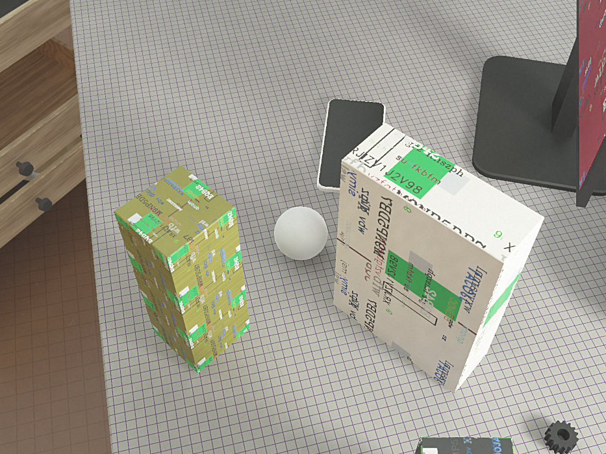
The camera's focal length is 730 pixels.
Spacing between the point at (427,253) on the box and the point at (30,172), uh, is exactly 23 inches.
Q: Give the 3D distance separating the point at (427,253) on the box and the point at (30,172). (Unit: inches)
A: 23 inches
